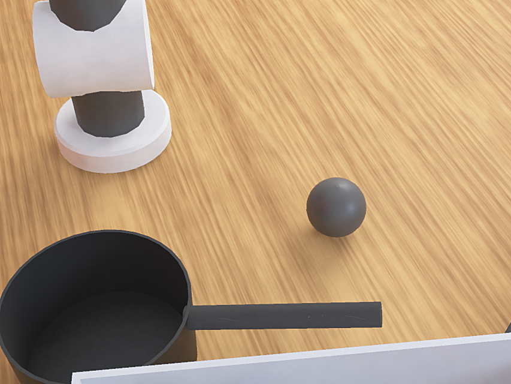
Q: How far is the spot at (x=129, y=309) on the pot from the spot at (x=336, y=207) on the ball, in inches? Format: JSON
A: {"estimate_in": 9.4}
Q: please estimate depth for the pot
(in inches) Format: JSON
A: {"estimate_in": 29.9}
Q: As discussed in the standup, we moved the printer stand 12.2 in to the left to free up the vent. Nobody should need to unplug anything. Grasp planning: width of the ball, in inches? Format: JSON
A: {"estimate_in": 2.5}
